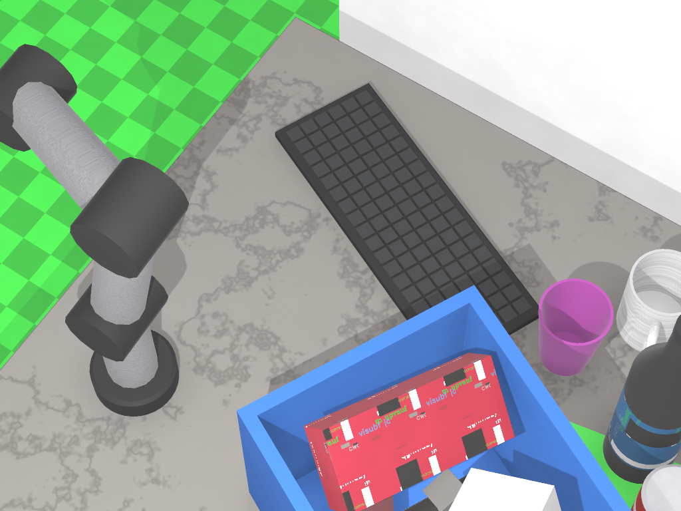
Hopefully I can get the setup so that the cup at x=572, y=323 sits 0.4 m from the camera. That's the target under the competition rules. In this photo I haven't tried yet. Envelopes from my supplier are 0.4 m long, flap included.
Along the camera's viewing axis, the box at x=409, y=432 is 1.5 m out.
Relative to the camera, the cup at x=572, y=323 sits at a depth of 1.7 m.
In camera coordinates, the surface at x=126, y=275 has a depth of 1.4 m.
